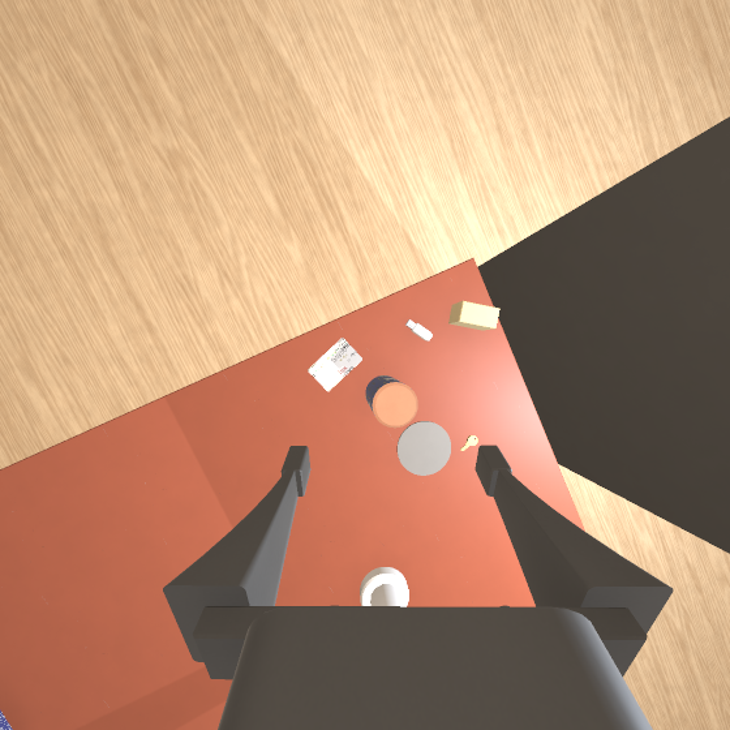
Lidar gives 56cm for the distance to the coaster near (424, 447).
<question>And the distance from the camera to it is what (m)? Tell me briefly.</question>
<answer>0.56 meters from the camera.</answer>
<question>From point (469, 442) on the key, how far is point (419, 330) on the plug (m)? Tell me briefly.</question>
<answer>I get 0.232 meters.</answer>
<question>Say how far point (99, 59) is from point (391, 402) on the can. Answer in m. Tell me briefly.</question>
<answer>Straight line: 1.906 meters.</answer>
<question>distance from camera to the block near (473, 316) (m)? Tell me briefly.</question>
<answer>The camera is 0.507 meters from the block near (473, 316).</answer>
